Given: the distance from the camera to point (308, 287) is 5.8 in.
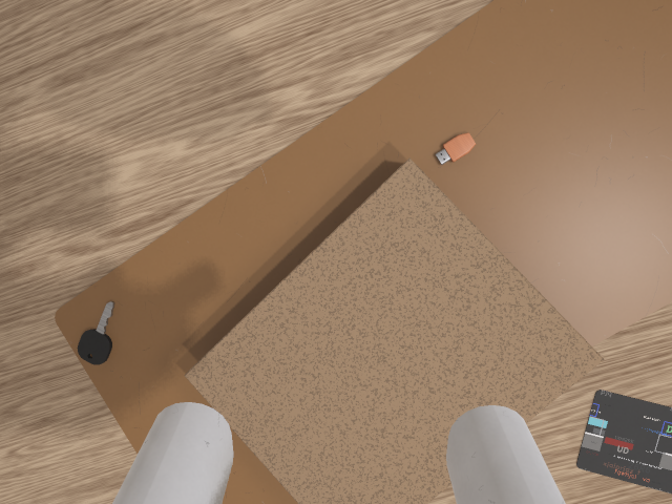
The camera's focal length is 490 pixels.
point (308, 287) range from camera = 5.8 in
